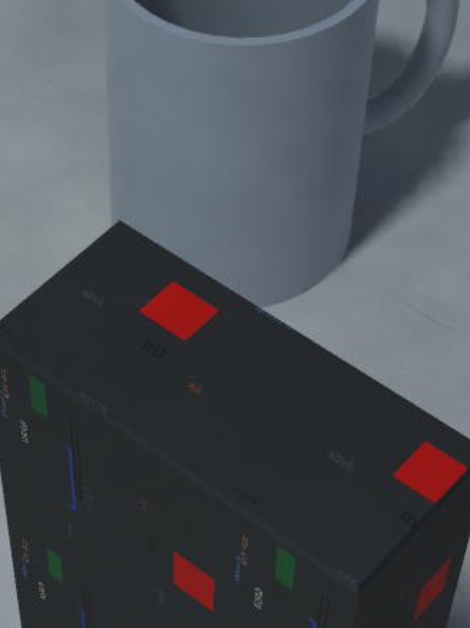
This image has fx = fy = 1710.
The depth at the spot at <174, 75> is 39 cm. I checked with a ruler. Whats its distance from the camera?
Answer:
39 cm
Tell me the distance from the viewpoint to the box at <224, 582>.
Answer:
24 cm
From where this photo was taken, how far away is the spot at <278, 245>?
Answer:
43 cm
